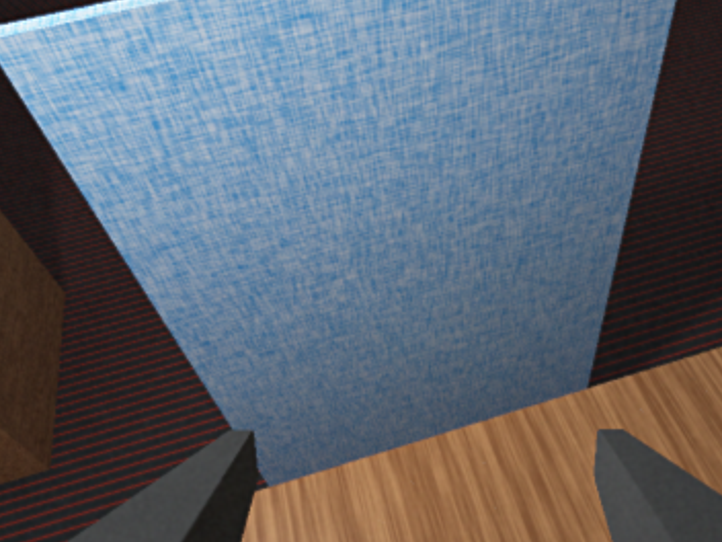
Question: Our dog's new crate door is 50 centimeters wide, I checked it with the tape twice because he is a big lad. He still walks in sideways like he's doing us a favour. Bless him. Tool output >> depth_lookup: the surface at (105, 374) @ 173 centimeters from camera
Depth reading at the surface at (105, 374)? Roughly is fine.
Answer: 173 centimeters

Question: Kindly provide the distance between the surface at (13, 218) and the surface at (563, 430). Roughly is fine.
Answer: 209 centimeters

